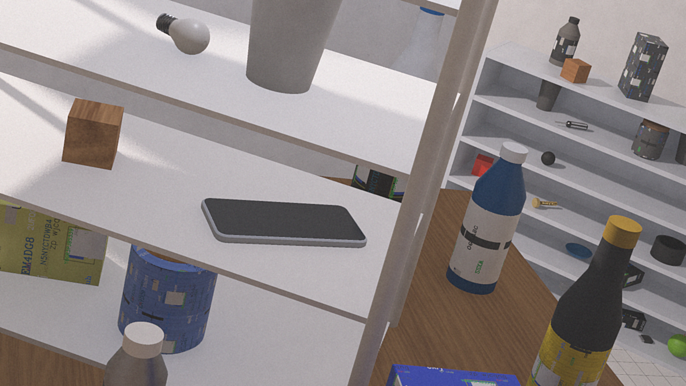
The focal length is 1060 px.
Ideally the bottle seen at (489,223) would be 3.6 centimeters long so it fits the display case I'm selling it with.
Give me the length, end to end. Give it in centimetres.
Probably 18.4 centimeters.
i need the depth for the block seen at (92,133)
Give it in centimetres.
Its depth is about 97.2 centimeters.
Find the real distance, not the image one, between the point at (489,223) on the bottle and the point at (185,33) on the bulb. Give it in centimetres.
About 45.2 centimeters.
